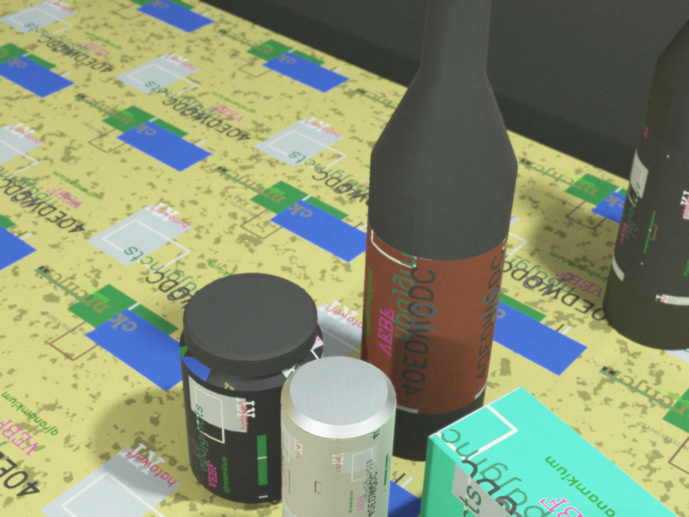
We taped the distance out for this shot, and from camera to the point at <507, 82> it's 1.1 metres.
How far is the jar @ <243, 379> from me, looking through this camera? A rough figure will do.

The depth is 0.53 metres.

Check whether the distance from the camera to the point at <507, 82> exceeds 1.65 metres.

no

